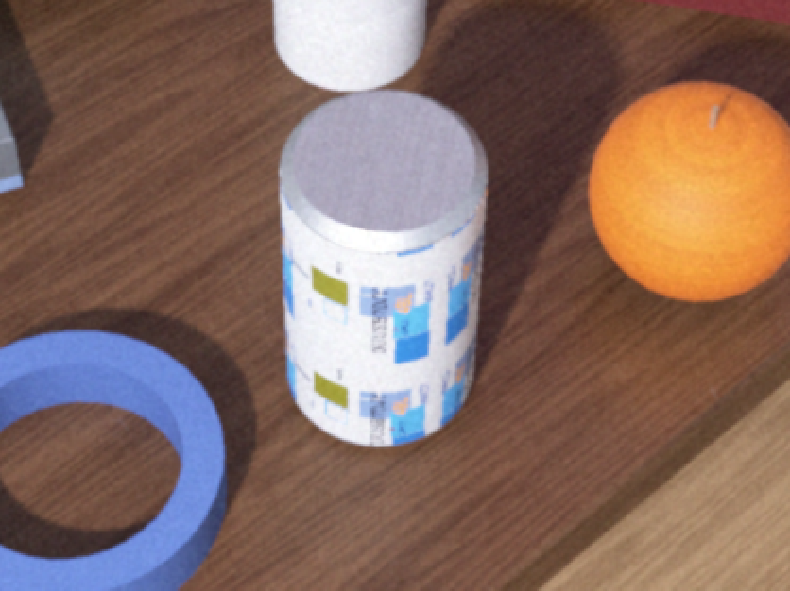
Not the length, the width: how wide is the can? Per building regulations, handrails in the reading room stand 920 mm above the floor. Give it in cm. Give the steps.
Depth ≈ 75.3 cm
Edges: (284, 268), (479, 268)
Span in the image = 479 - 284 = 195 px
Focal length ≈ 2320 px
Real span = depth × span in the image / focal length = 75.3 × 195 / 2320 = 6.3 cm
